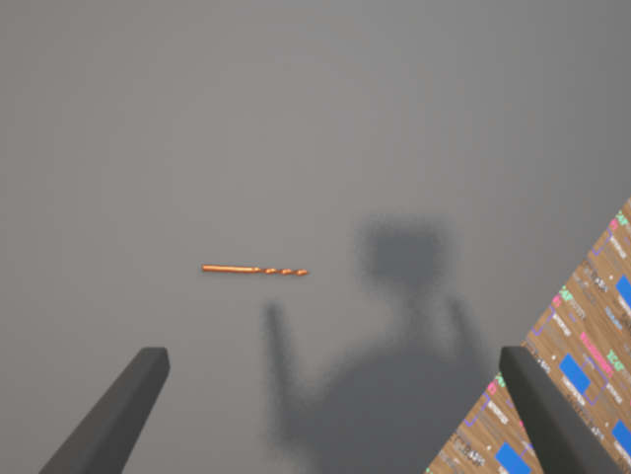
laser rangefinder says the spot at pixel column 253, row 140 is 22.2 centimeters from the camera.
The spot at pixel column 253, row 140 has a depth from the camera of 22.2 centimeters.
